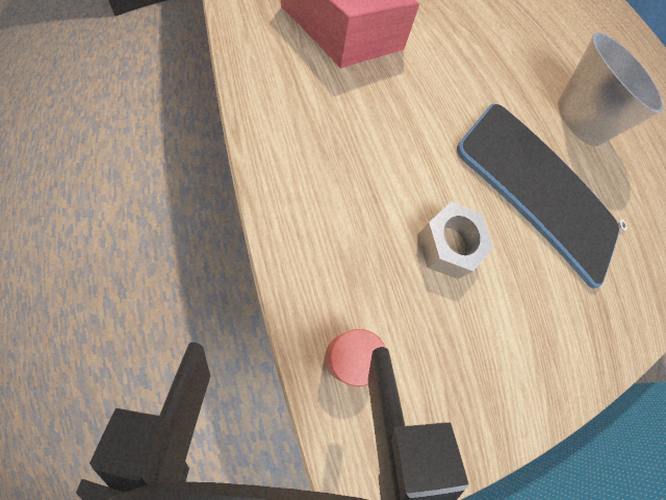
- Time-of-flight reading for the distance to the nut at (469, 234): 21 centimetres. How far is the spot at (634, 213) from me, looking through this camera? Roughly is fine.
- 25 centimetres
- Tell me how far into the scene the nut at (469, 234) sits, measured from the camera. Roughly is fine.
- 21 centimetres
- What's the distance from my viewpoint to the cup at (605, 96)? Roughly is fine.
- 21 centimetres
